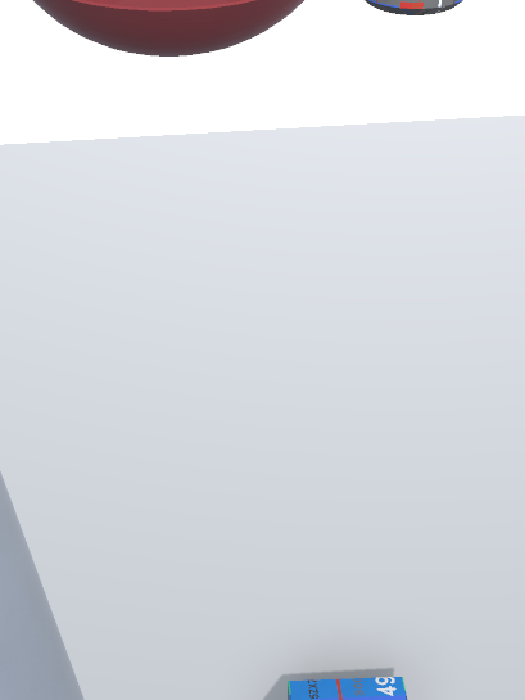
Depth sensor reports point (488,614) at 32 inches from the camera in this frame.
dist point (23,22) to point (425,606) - 11.7 inches.
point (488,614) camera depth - 32 inches.
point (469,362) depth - 29.1 inches.
